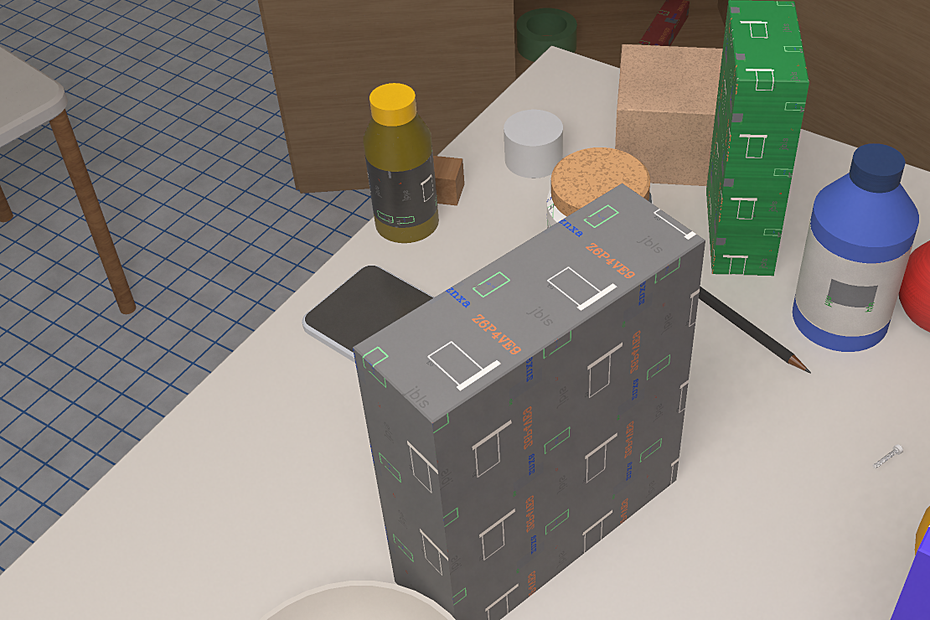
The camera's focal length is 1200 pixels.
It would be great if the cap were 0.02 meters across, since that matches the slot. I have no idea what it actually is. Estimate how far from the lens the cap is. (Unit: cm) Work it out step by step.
Real span ≈ 4.3 cm
Edge pixels: (504, 144), (562, 144)
Span in pixels = 562 − 504 = 58 px
Distance from the camera = focal length × real span / span in pixels = 1200 × 4.3 / 58 = 89.0 cm
